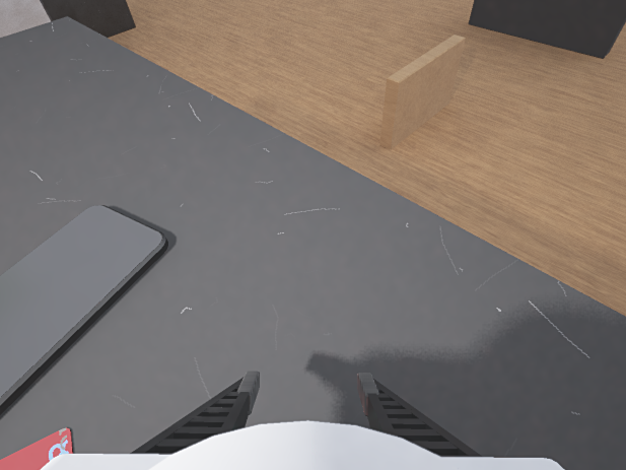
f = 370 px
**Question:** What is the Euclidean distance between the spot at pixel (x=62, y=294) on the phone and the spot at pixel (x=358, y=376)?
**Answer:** about 178mm

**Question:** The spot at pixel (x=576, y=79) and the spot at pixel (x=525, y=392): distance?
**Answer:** about 2324mm

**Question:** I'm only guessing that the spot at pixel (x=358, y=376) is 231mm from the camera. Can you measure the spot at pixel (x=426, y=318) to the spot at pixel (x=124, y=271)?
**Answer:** about 179mm

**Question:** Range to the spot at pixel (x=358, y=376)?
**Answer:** about 152mm

